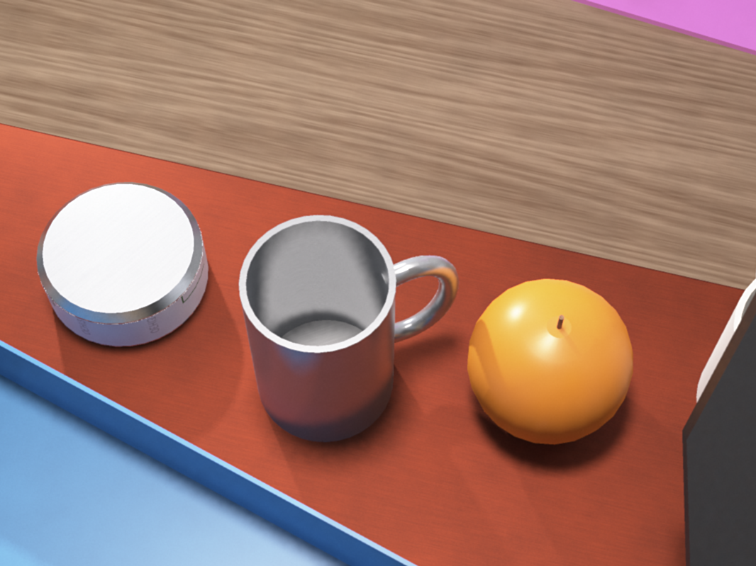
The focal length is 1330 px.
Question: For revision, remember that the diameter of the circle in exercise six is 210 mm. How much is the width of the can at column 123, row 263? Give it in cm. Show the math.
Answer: Distance: about 68.6 cm
Edges: (44, 288), (202, 240)
Span in pixels = sqrt((202 - 44)^2 + (288 - 240)^2) = 165 px
Real span = distance * span in pixels / focal length = 68.6 * 165 / 1330 = 8.5 cm
